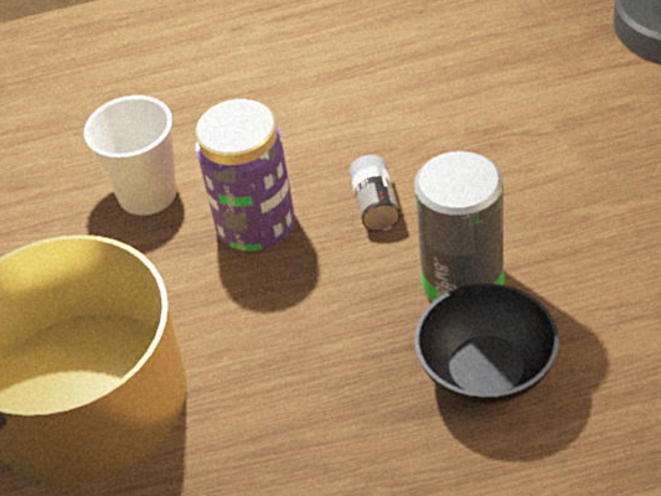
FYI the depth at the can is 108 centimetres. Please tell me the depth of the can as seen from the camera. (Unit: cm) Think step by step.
Distance from the camera = 108.0 cm (as stated)
No estimate is needed, so the answer is 108.0 cm.
